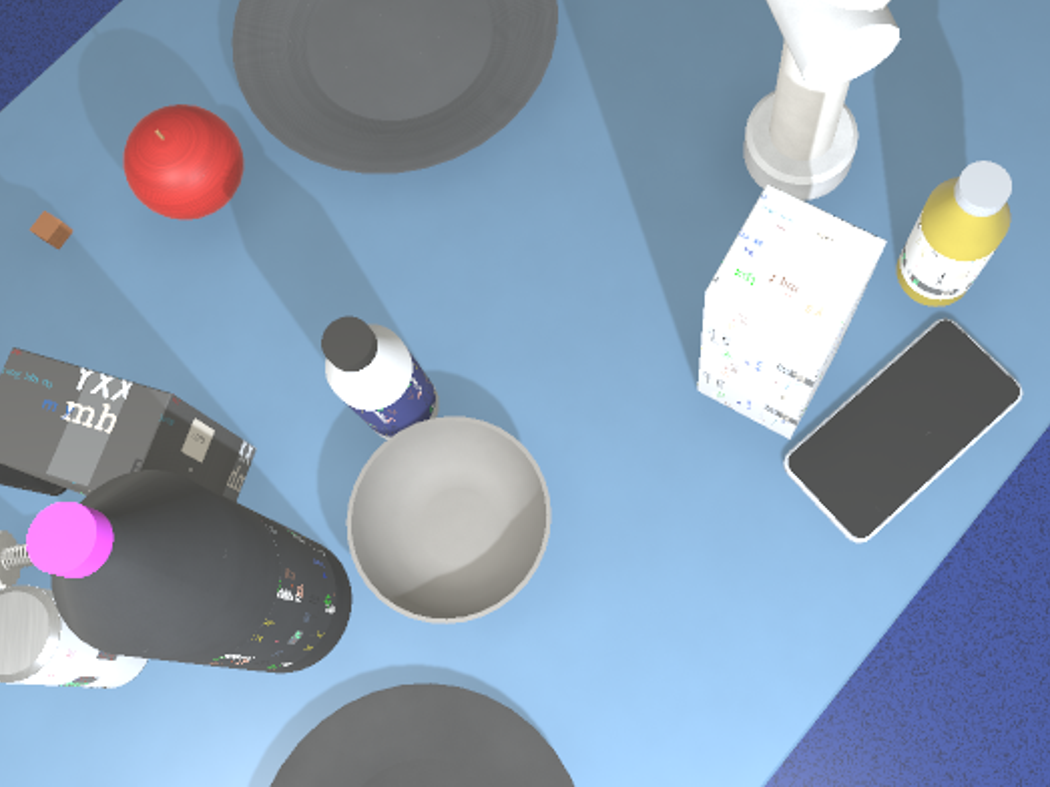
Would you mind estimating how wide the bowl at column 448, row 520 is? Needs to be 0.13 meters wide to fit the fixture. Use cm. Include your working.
Depth: about 76.9 cm
Edge pixels: (374, 593), (522, 446)
Span in pixels = sqrt((522 - 374)^2 + (593 - 446)^2) = 209 px
Focal length: about 1200 px
Actual span = depth * span in pixels / focal length = 76.9 * 209 / 1200 = 13.4 cm
